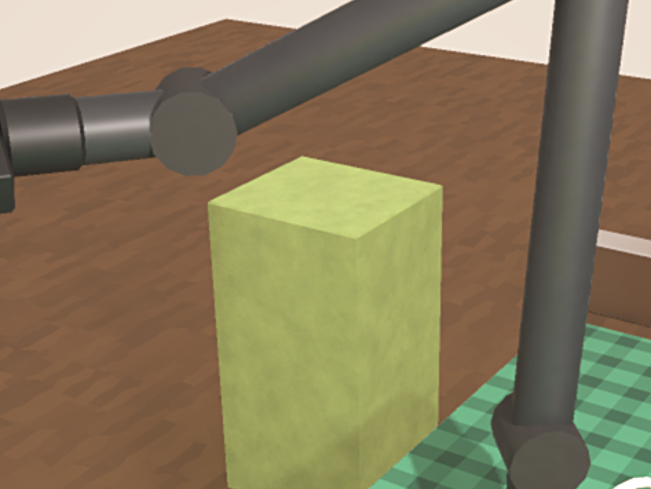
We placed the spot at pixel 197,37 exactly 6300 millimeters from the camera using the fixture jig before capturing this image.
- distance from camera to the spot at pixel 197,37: 6300 millimeters
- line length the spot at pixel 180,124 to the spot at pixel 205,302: 2714 millimeters
